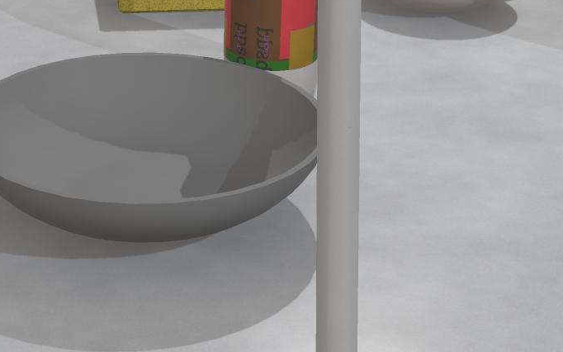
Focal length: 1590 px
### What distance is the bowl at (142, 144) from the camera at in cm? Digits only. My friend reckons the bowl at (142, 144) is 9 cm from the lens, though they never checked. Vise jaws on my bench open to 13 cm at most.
69.8

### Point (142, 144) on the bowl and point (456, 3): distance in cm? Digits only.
23.6

